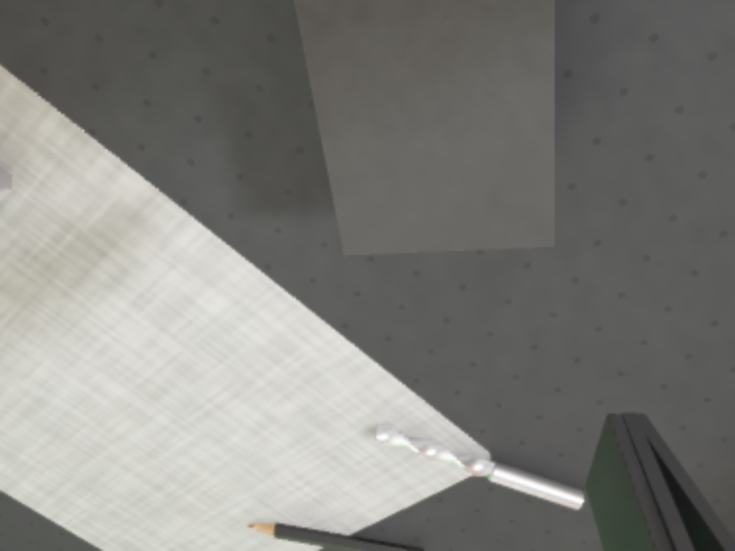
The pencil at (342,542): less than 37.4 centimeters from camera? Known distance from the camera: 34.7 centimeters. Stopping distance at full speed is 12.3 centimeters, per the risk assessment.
Yes

